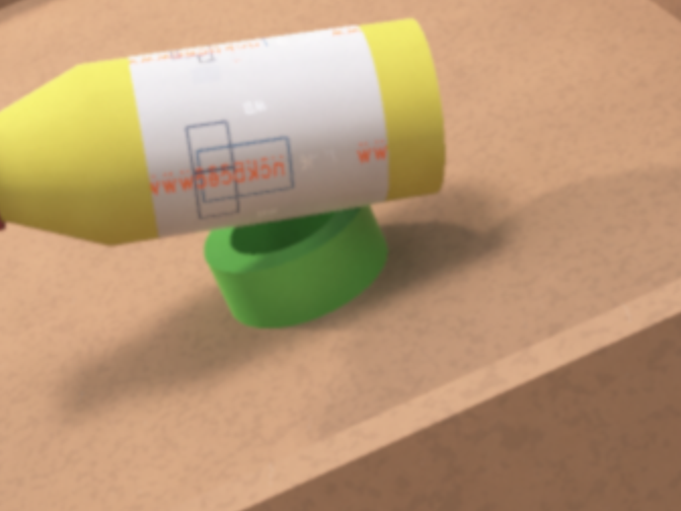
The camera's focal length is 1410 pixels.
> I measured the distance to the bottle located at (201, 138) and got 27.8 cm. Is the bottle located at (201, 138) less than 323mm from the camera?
Yes
